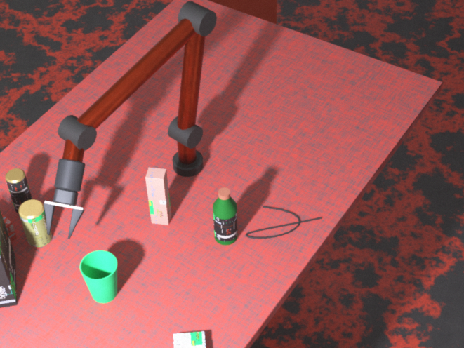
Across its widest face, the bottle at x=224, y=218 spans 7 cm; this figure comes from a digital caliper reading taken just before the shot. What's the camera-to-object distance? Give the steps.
True size ≈ 7.0 cm, as given
Edge pixels: (213, 216), (236, 216)
Size in the image = 236 - 213 = 23 px
Focal length ≈ 870 px
Distance from the camera = focal length · true size / size in the image = 870 · 7.0 / 23 = 264.8 cm
